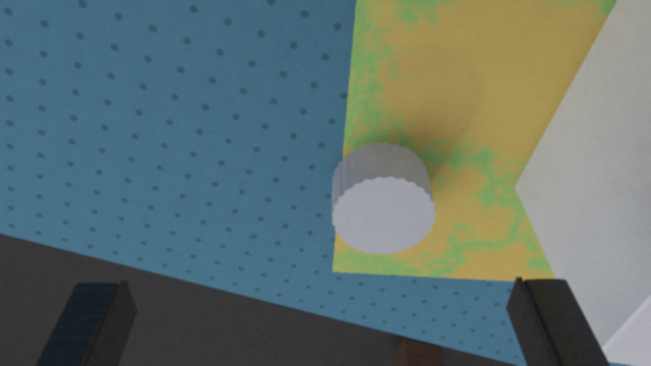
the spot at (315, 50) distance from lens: 6.9 inches
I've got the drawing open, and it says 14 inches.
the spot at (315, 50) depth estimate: 14 inches
